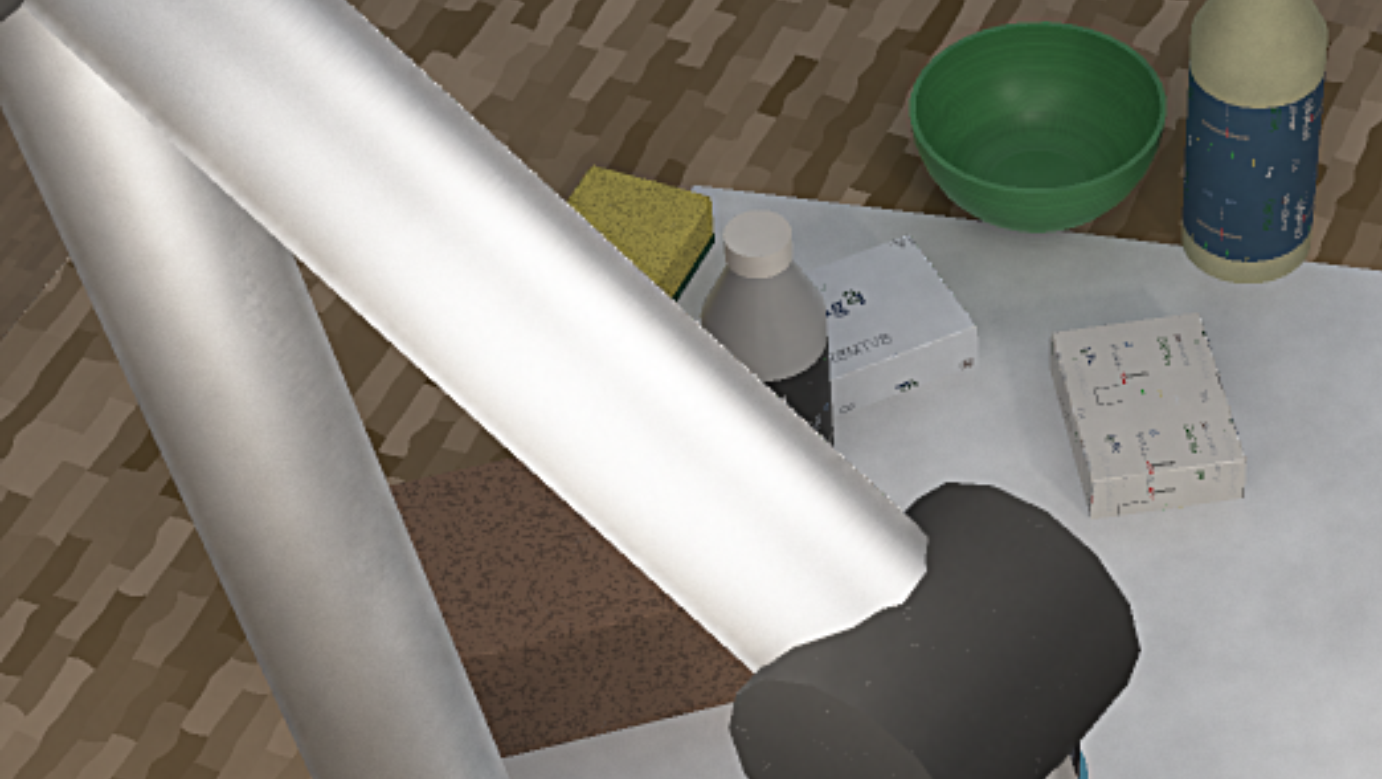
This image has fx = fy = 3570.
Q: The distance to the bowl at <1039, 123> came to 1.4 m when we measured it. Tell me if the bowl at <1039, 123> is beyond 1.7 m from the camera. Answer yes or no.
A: no
